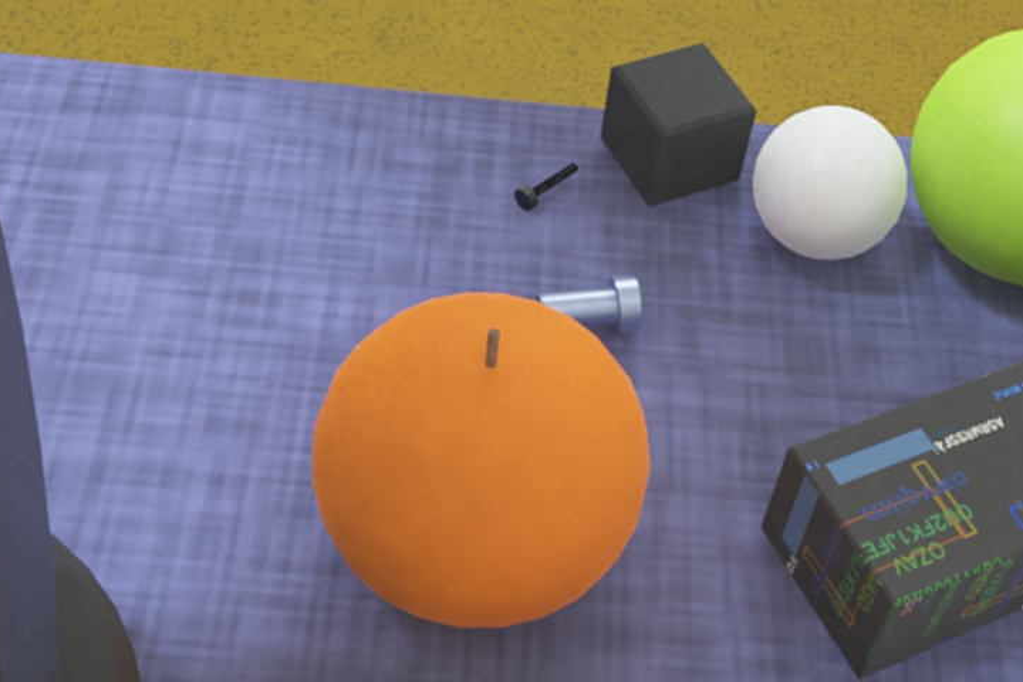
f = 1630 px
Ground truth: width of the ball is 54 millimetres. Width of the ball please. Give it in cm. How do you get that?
Physical span ≈ 5.4 cm (as stated)
No estimate is needed, so the answer is 5.4 cm.
